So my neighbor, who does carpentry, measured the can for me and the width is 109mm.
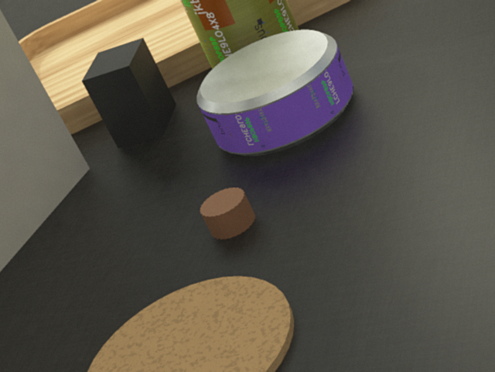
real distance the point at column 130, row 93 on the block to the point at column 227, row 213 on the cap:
211mm
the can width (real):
109mm
